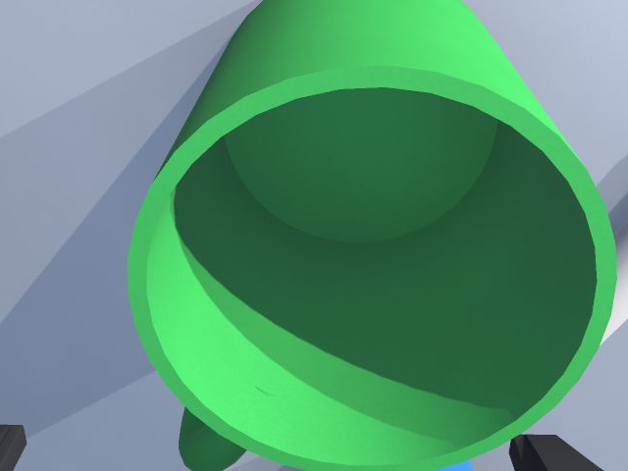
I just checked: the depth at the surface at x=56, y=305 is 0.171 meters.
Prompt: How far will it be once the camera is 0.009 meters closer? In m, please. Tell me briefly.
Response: That would be 0.162 meters.

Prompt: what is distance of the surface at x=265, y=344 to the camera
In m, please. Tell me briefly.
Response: The depth is 0.118 meters.

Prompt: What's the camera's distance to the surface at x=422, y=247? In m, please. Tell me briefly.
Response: The depth is 0.148 meters.

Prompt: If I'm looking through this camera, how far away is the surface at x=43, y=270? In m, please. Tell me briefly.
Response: That's 0.166 meters.

